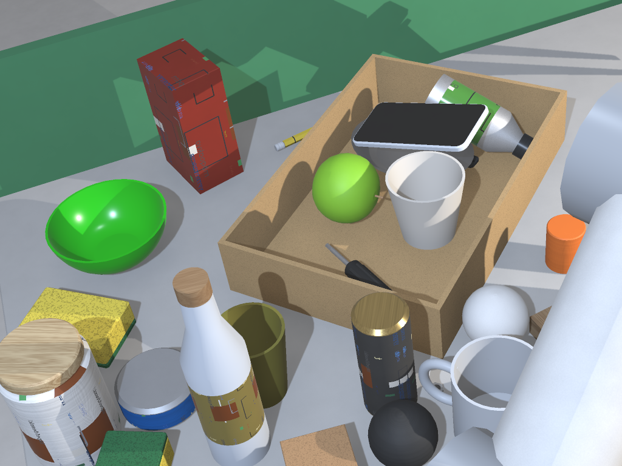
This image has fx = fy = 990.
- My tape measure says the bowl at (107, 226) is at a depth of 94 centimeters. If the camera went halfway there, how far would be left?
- 47 centimeters
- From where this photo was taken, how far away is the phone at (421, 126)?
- 89.7 centimeters
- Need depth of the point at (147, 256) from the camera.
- 91.2 centimeters
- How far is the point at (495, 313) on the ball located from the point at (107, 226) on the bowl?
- 38.9 centimeters
